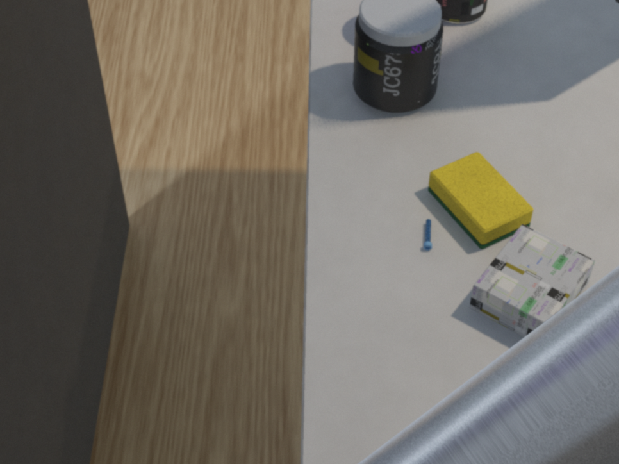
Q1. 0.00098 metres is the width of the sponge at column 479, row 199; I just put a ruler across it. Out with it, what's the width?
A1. About 0.062 metres, going by the photo. Is 0.00098 metres a typo?

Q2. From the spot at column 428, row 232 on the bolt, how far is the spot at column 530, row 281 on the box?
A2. I get 0.114 metres.

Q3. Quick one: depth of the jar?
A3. The camera is 1.037 metres from the jar.

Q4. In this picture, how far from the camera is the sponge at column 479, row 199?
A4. 0.987 metres or so.

